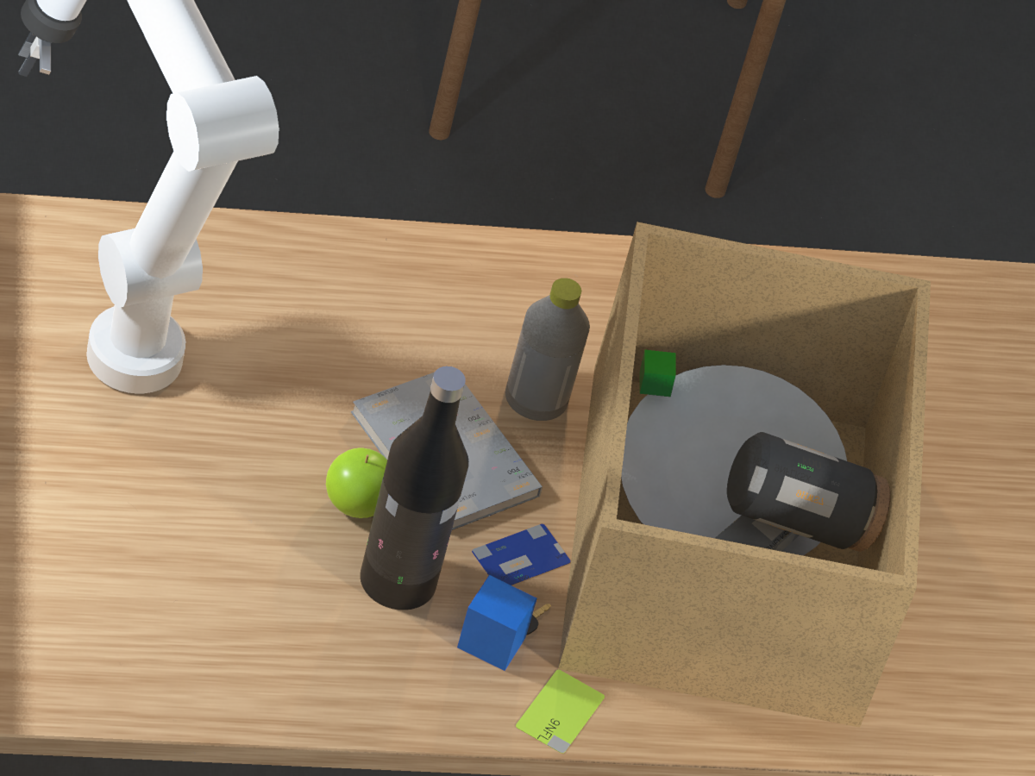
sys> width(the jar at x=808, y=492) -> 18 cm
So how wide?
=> 18 cm
